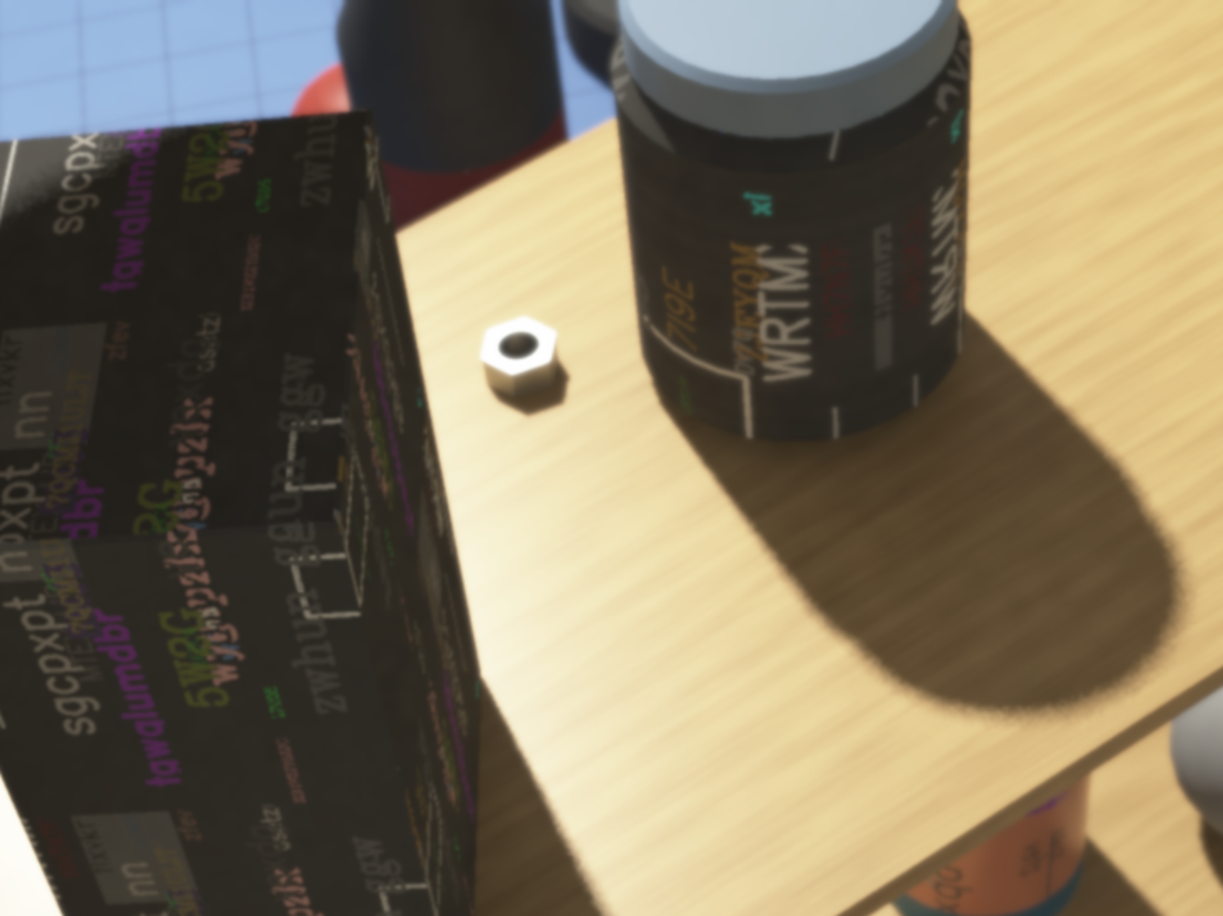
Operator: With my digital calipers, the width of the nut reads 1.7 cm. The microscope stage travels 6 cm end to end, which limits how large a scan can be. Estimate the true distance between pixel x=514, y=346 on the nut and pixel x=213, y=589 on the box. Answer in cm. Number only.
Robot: 24.1
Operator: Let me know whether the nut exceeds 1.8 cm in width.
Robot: No
